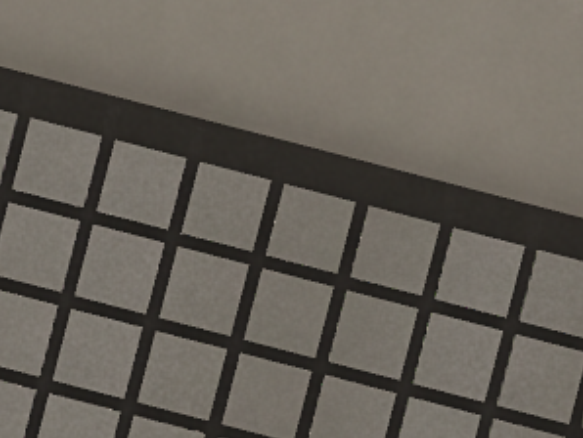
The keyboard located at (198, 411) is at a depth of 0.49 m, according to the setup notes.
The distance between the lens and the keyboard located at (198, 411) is 0.49 m.
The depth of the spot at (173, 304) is 0.49 m.
